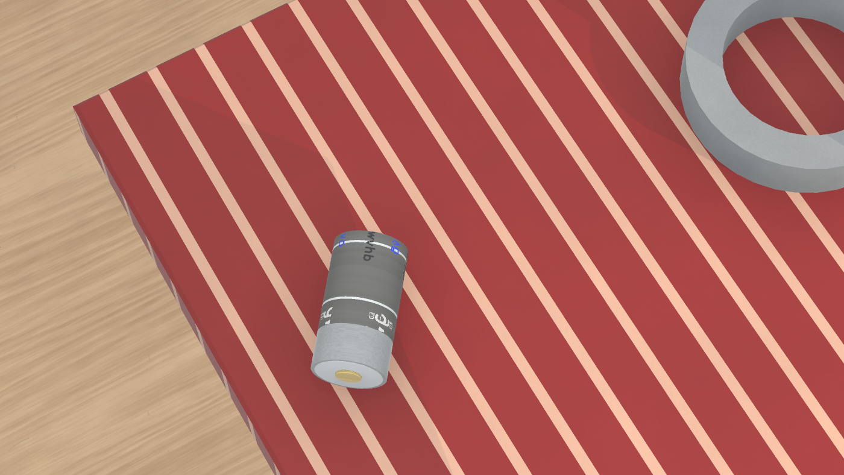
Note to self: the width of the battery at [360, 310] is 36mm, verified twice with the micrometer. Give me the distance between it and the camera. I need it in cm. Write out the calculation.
Actual span = 3.6 cm (given)
Edges: (322, 303), (397, 315)
Apparent span = sqrt((397 - 322)^2 + (315 - 303)^2) = 76 px
Focal length: about 2010 px
Depth = focal length * actual span / apparent span = 2010 * 3.6 / 76 = 95.2 cm
